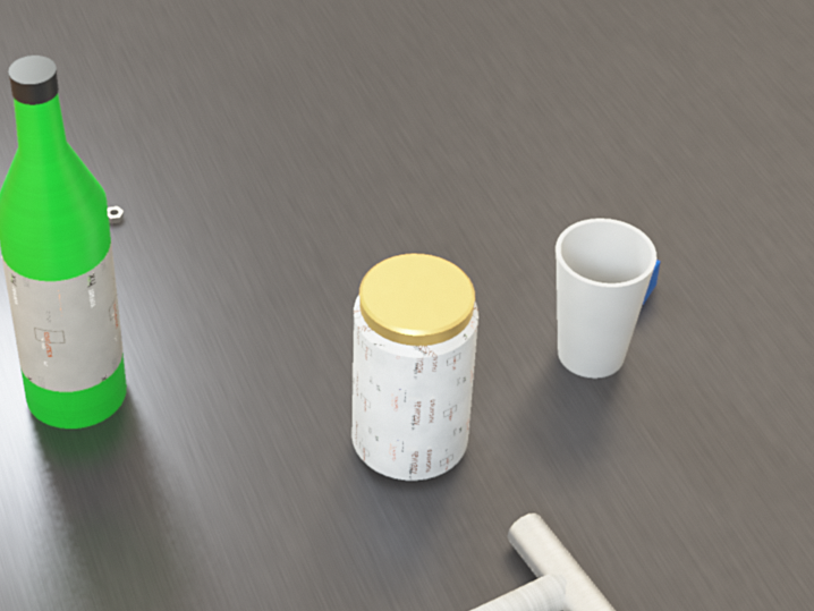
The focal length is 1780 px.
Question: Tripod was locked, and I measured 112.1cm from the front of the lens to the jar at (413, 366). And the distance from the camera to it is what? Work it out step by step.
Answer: Distance = 112.1 cm (given)
No estimate is needed, so the answer is 112.1 cm.
